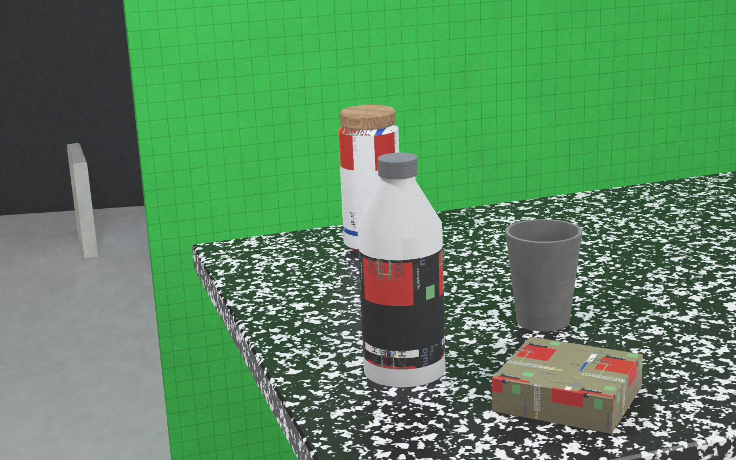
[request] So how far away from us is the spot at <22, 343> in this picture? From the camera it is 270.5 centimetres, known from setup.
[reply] 270.5 centimetres.
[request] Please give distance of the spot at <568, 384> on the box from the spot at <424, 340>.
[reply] About 12.1 centimetres.
